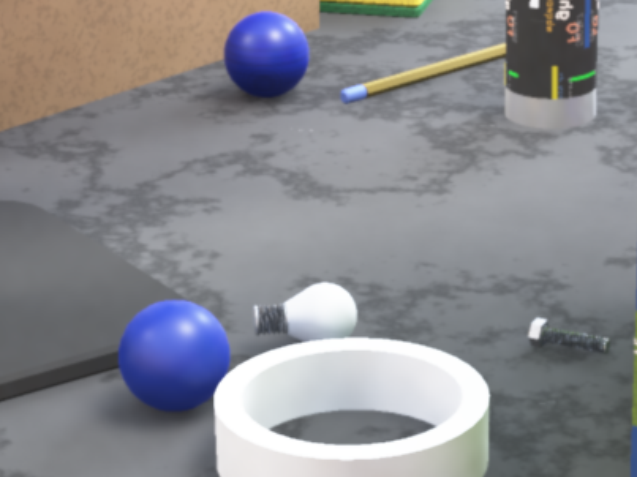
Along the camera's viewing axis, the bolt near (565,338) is 88 cm out.
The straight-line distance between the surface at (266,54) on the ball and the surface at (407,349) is 35 cm.
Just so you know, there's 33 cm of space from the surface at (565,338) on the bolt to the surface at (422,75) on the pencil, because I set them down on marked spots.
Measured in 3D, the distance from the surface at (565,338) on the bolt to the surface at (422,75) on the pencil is 33 cm.
